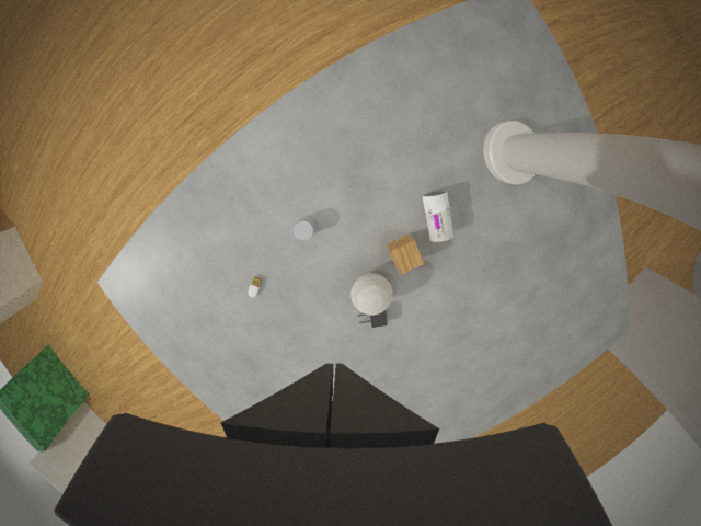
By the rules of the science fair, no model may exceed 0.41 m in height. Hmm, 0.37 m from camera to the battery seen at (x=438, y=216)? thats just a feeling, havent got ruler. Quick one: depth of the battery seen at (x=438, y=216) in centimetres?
35.6 cm
